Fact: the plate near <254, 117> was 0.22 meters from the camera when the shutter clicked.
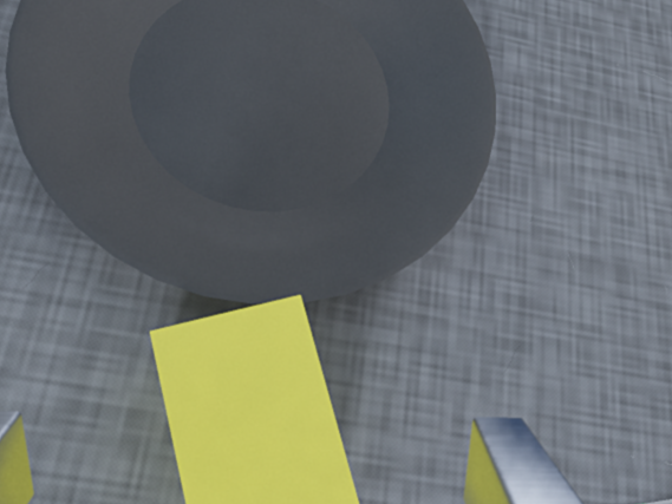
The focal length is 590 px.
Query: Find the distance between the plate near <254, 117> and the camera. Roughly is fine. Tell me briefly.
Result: It's 0.22 meters.
